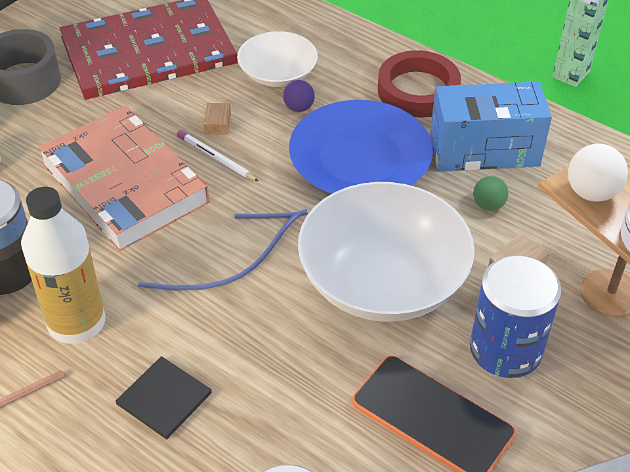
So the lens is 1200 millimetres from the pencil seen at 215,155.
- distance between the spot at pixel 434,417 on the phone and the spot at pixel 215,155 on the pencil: 420 millimetres
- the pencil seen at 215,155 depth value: 1200 millimetres
